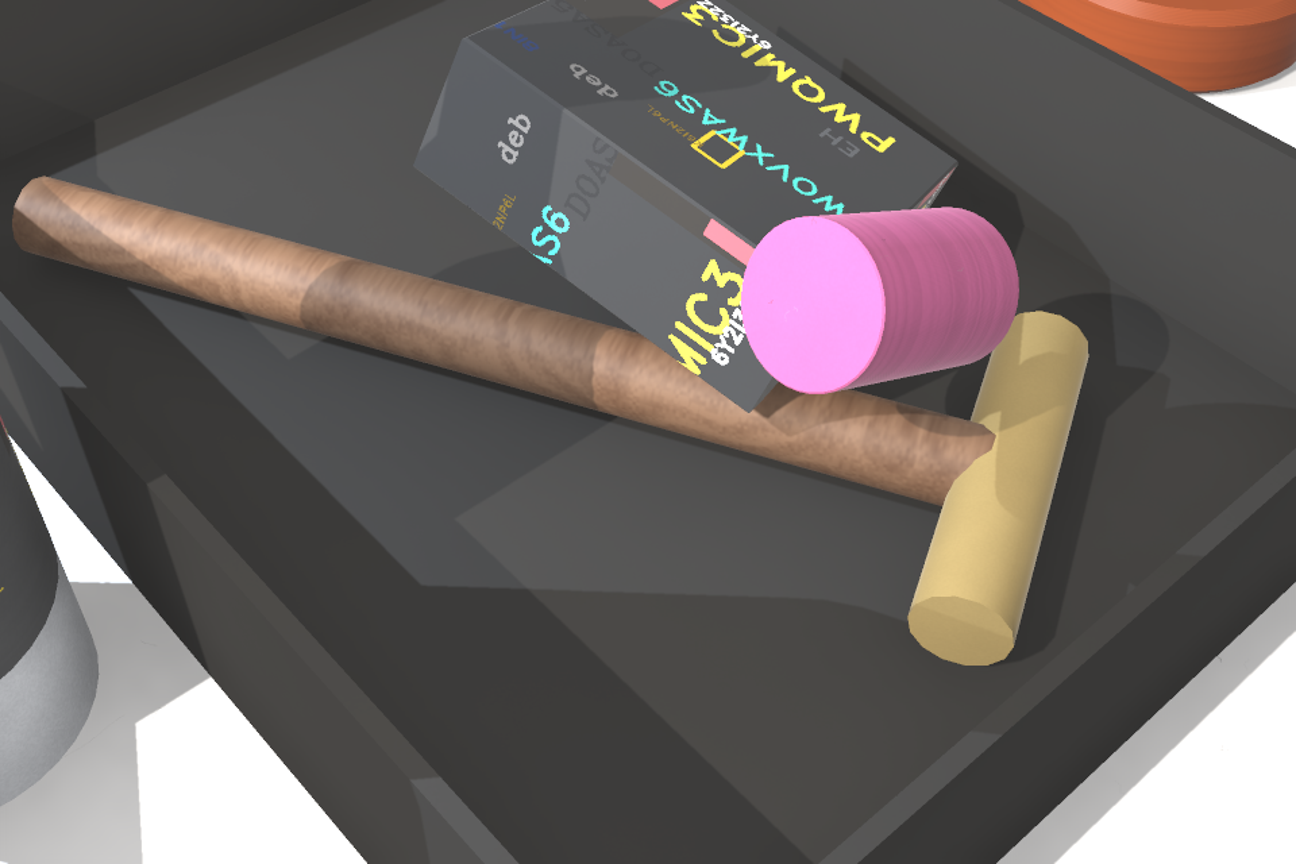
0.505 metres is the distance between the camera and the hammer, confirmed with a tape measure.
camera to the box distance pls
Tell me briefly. The box sits 0.471 metres from the camera.
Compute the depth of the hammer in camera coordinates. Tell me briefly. The distance between the lens and the hammer is 0.505 metres.
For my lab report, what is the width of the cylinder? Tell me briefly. In reality, the cylinder is 0.044 metres wide.
